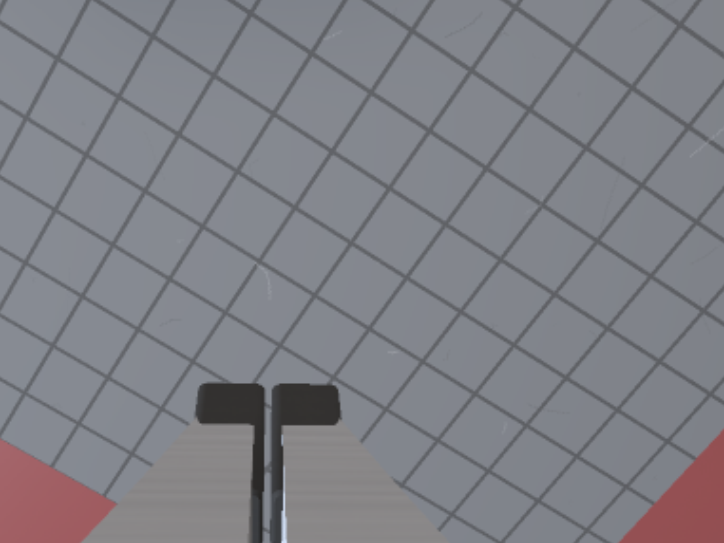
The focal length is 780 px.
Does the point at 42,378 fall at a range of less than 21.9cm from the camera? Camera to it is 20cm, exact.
yes

